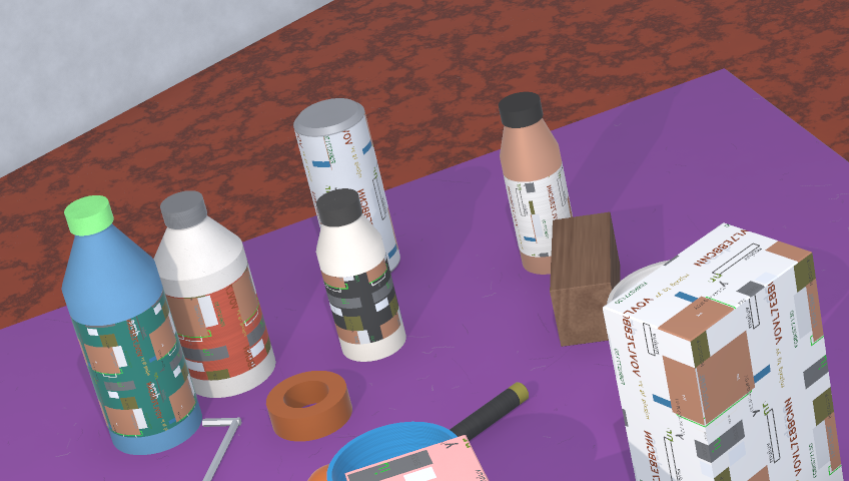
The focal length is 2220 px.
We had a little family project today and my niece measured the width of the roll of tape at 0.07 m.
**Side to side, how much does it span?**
0.07 m

